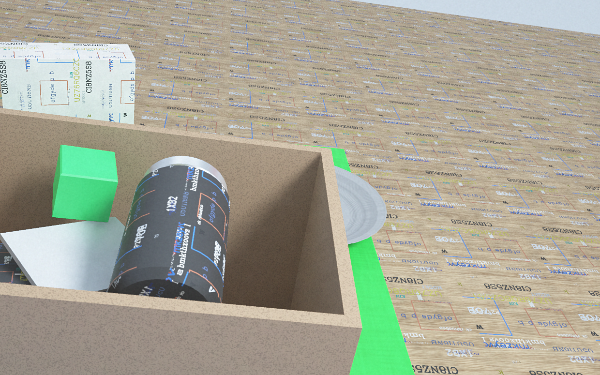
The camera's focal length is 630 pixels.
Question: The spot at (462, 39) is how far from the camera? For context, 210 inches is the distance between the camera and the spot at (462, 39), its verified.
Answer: The spot at (462, 39) has a depth from the camera of 210 inches.

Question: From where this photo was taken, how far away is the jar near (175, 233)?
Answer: The distance between the lens and the jar near (175, 233) is 21.5 inches.

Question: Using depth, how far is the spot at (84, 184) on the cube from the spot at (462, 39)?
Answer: The Euclidean distance from the spot at (84, 184) on the cube to the spot at (462, 39) measures 200.3 inches.

